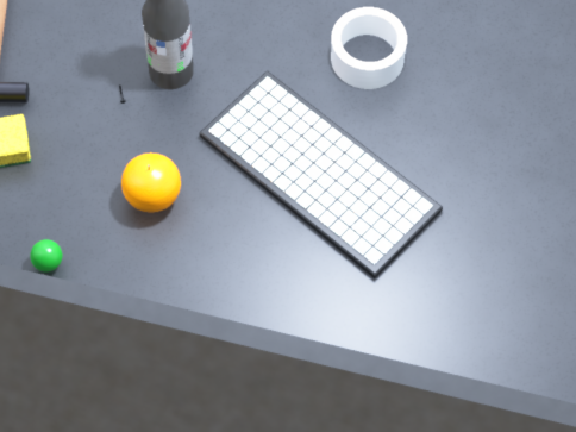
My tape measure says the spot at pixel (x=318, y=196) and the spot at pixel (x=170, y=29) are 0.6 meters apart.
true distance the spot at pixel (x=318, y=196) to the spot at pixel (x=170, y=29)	0.6 meters
